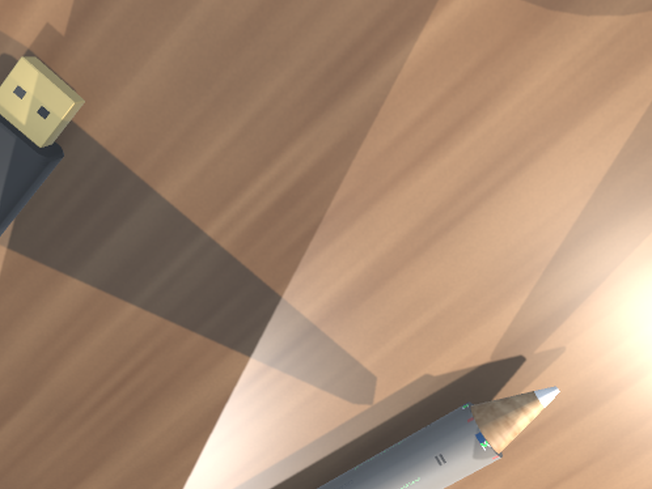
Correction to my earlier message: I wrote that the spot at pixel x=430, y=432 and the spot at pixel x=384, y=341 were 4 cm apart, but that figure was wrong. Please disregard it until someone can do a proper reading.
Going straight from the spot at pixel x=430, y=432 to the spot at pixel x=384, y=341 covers 2.3 cm.
